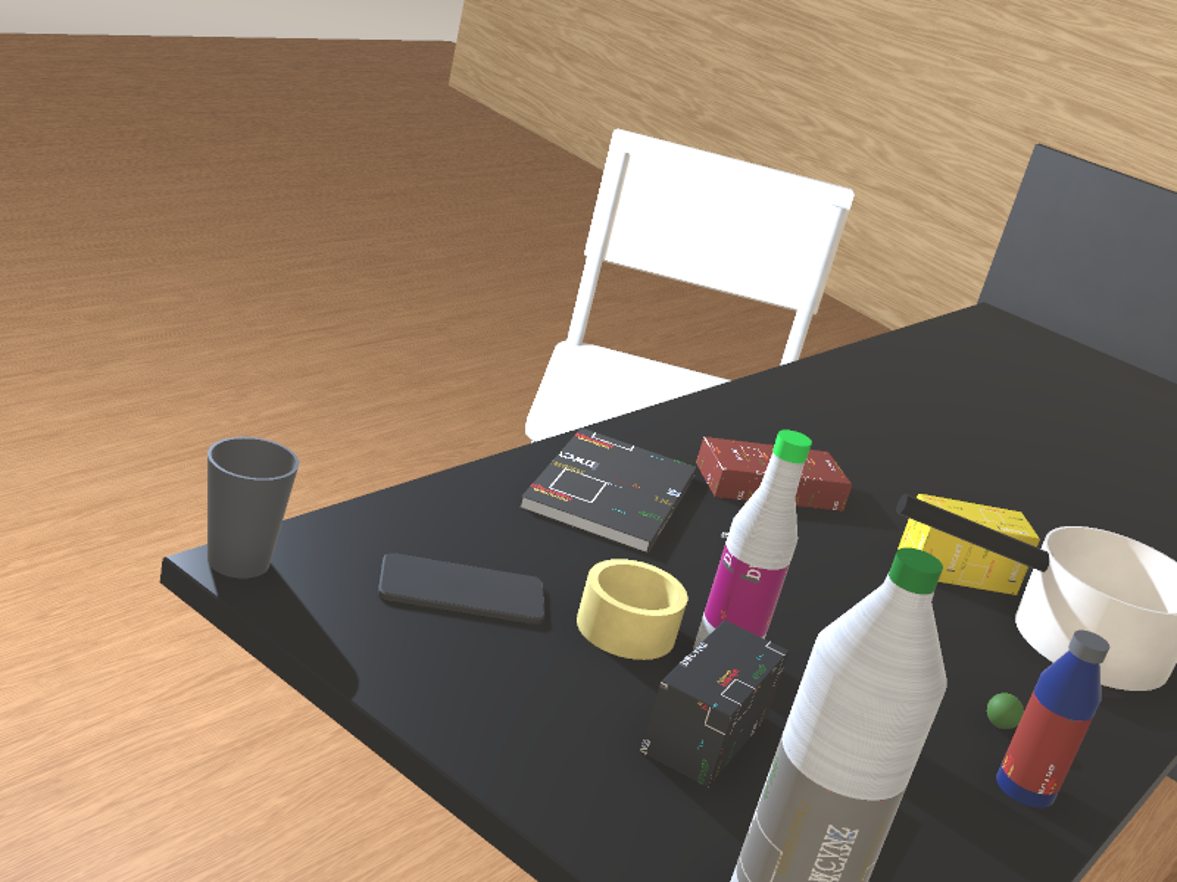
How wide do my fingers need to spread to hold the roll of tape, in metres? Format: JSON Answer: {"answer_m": 0.09}
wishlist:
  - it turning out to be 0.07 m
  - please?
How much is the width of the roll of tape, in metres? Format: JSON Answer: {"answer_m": 0.09}
